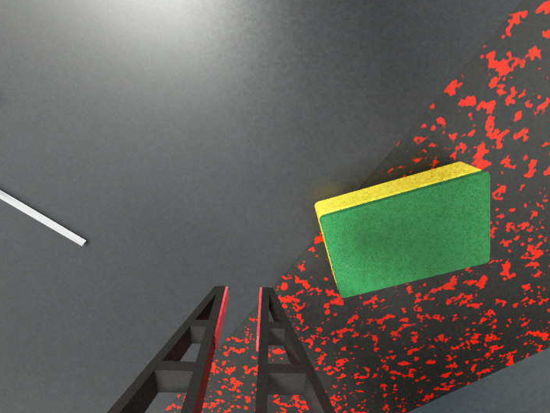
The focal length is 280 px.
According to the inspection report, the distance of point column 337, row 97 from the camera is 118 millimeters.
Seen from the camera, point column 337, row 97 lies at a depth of 118 millimeters.
